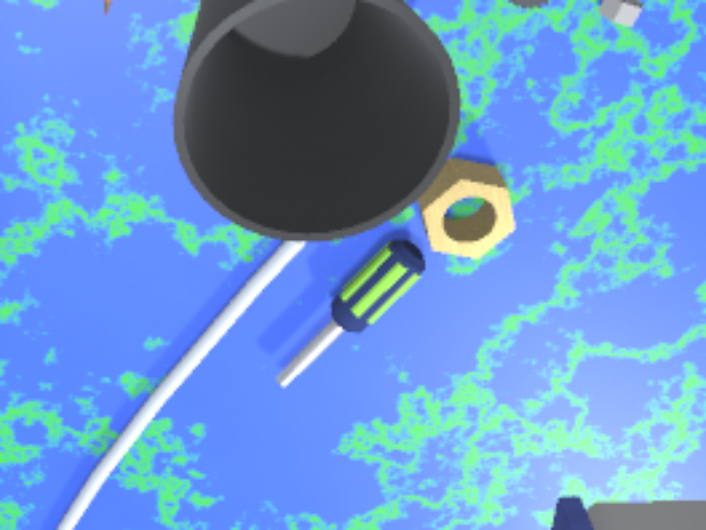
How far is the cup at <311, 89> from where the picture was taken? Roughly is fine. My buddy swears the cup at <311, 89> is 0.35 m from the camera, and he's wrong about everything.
Roughly 0.38 m.
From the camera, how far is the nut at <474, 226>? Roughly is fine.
Roughly 0.45 m from the viewpoint.
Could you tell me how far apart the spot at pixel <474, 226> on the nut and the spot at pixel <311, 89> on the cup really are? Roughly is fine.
Roughly 0.1 m in a straight line.
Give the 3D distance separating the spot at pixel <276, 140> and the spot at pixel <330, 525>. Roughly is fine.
0.24 m
